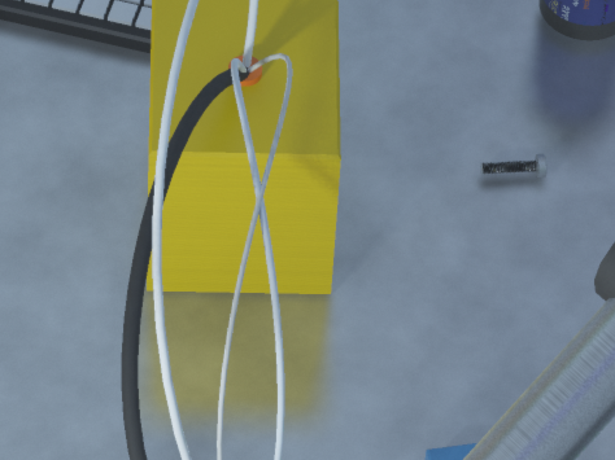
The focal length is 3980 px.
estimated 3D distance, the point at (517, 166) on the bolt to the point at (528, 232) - 0.05m
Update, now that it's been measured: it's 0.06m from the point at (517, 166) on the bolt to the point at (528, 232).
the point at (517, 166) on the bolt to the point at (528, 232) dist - 0.06m
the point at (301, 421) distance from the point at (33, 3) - 0.47m
